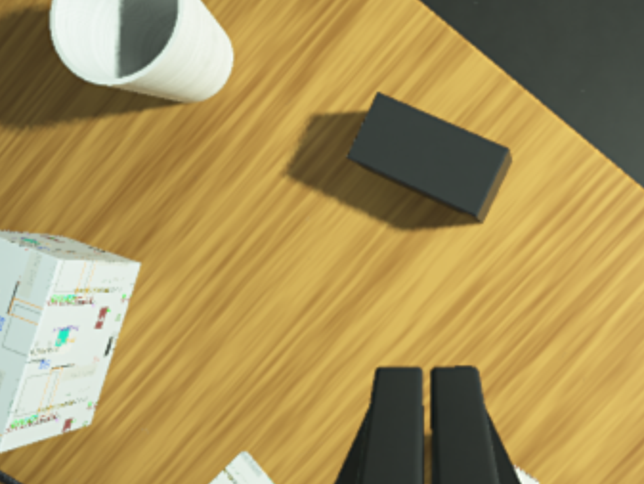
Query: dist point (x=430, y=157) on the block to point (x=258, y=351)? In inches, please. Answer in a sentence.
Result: That's roughly 6.5 inches.
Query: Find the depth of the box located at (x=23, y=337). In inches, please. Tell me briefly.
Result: Estimated at 15.4 inches.
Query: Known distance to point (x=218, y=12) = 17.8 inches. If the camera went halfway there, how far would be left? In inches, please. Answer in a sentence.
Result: It works out to 8.9 inches.
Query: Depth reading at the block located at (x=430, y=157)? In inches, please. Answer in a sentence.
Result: The camera is 14.1 inches from the block located at (x=430, y=157).
